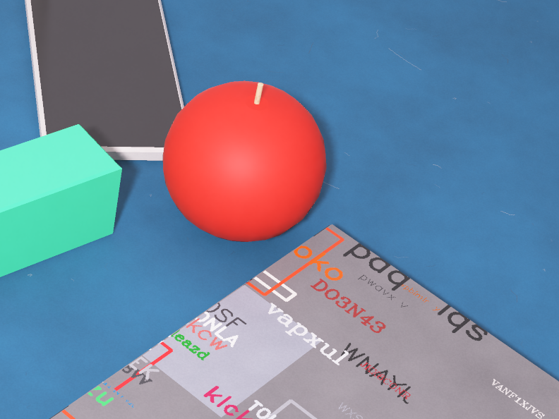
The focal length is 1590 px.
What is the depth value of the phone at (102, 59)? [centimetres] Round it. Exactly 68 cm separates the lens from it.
68
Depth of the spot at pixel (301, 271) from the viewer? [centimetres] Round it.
59
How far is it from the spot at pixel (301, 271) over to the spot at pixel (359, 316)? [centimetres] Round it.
3
